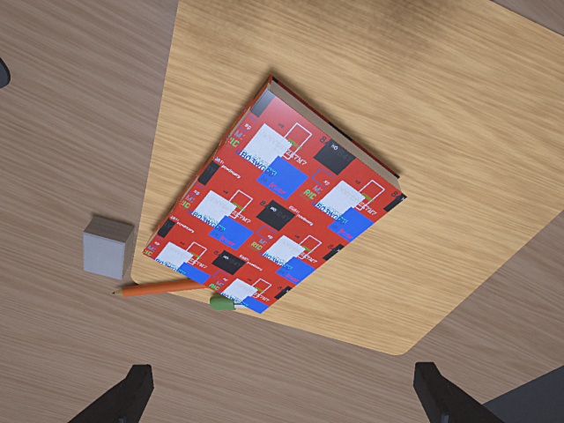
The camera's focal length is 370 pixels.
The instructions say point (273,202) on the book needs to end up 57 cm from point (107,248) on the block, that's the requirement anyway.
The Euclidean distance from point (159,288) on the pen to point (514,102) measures 34 cm.
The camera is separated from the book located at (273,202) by 27.5 cm.
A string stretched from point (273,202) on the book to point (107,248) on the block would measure 15.7 cm.
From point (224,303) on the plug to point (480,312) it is 26.4 cm.
